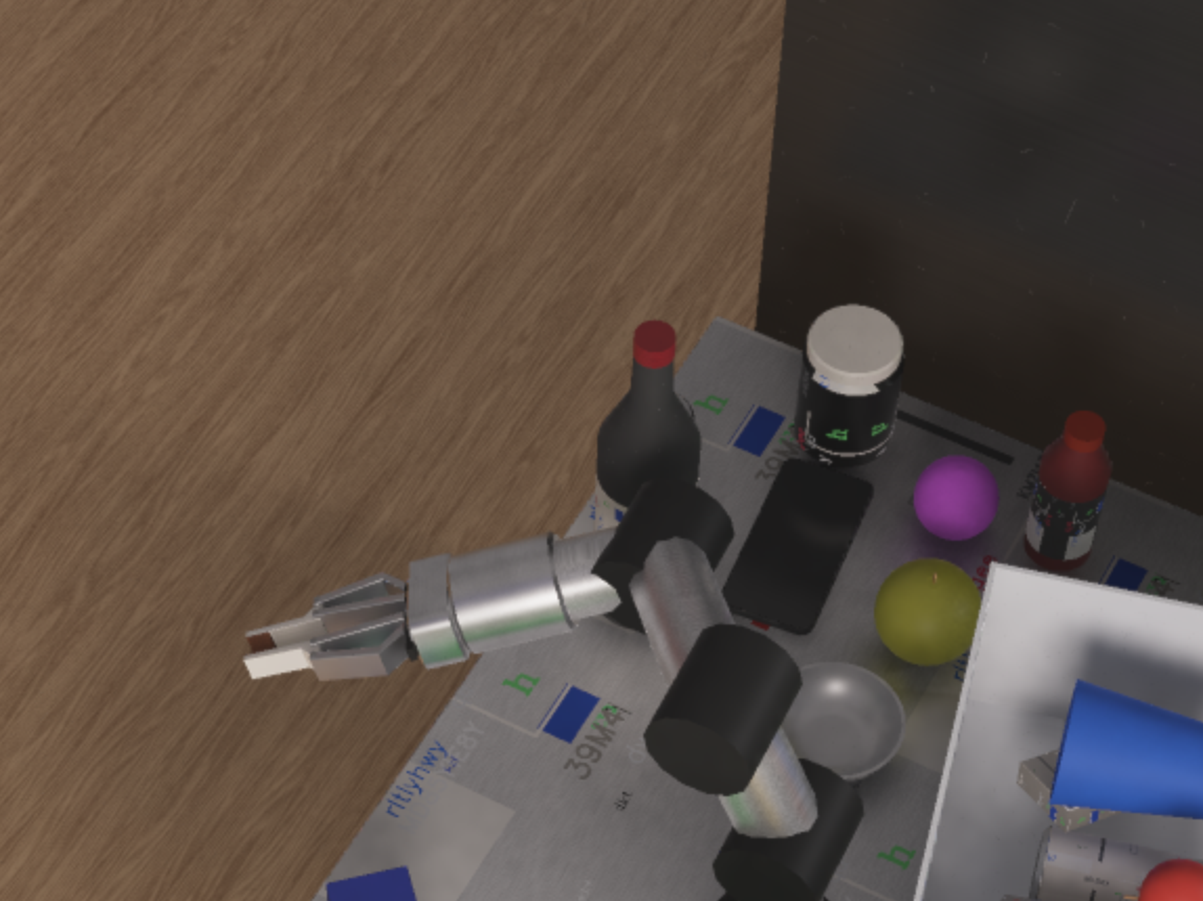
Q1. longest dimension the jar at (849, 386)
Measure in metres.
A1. Approximately 0.13 meters.

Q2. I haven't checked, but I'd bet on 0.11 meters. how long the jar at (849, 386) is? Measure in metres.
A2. Approximately 0.13 meters.

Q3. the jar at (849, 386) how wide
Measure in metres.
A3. Approximately 0.08 meters.

